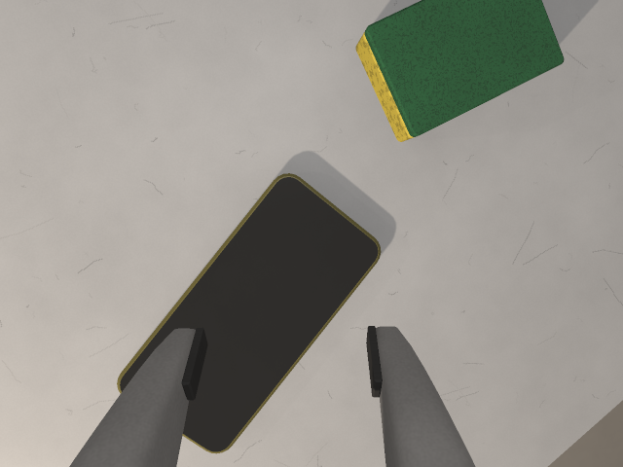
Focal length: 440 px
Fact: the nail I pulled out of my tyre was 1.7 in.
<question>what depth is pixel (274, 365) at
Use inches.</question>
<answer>9.6 in</answer>
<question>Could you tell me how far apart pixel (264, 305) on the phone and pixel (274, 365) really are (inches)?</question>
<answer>1.4 in</answer>
